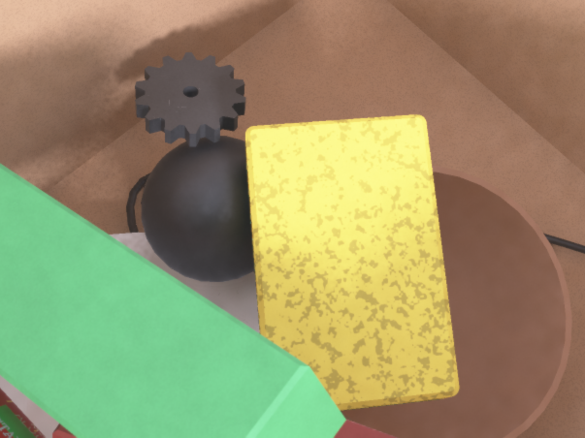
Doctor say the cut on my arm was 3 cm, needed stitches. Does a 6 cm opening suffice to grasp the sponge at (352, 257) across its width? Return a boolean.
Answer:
false
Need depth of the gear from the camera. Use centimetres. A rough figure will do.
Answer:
46 cm
